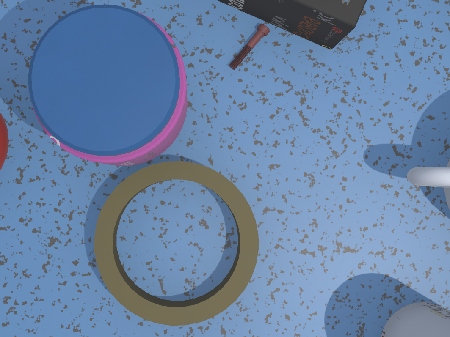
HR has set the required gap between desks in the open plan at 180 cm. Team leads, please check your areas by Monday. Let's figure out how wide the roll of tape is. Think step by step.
Depth ≈ 45.4 cm
Edge pixels: (94, 243), (258, 243)
Size in the image = 258 - 94 = 164 px
Focal length ≈ 770 px
Actual size = depth × size in the image / focal length = 45.4 × 164 / 770 = 9.7 cm
